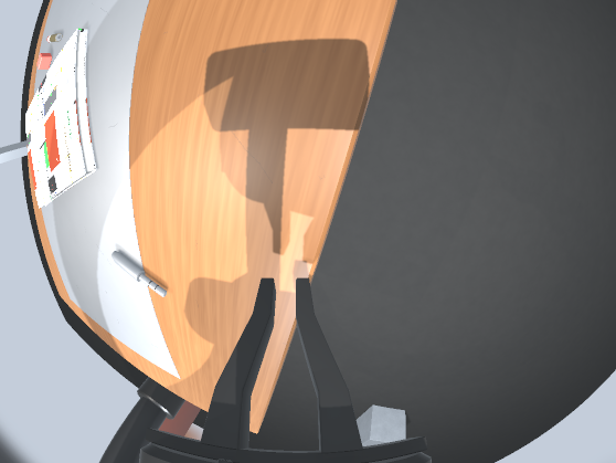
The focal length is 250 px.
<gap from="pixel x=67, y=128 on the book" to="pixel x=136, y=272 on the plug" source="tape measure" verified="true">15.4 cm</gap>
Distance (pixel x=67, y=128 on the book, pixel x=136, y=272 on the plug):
15.4 cm.
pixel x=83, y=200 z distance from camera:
17.6 cm.
